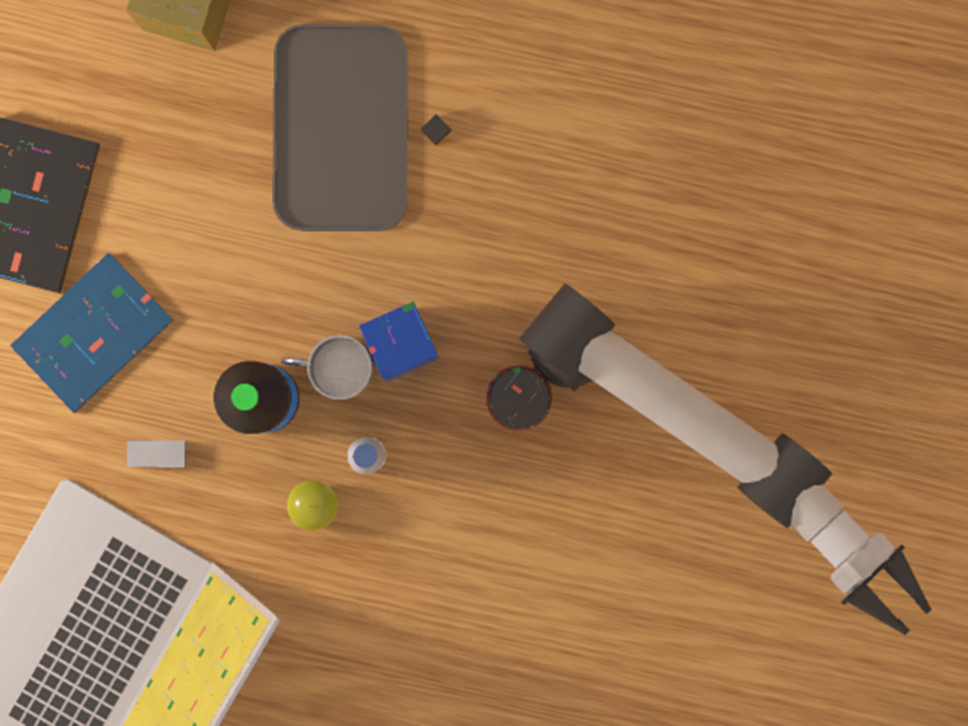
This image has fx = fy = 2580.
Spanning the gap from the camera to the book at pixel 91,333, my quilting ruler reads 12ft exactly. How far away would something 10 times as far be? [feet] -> 120ft
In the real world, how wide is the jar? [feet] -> 0.3ft
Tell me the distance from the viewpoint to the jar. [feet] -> 11.5ft
